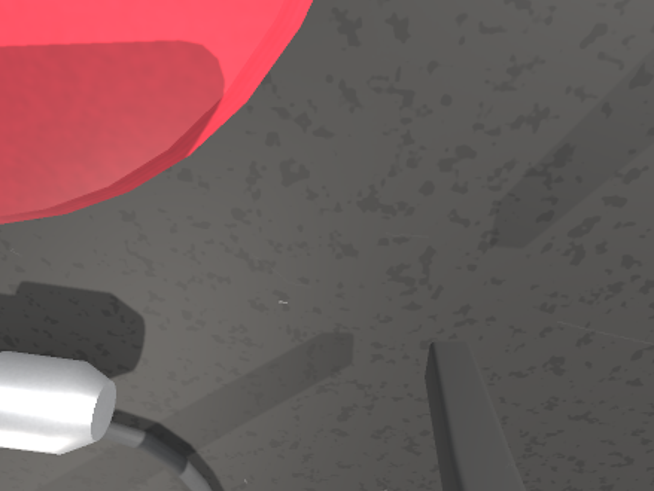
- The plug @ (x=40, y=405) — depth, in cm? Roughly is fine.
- About 11 centimetres
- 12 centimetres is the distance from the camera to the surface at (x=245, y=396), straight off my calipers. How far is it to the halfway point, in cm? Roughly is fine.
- 6 centimetres
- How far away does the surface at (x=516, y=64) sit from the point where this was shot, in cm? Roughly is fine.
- About 7 centimetres
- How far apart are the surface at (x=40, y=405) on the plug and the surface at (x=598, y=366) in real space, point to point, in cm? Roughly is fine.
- About 11 centimetres
